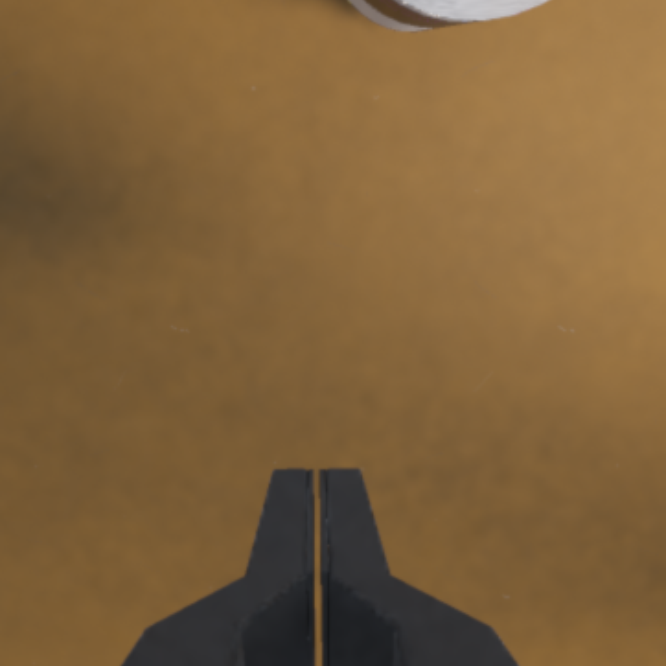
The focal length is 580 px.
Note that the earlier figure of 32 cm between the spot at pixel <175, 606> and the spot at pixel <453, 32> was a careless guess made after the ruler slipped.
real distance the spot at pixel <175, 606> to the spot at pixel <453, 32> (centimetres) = 36
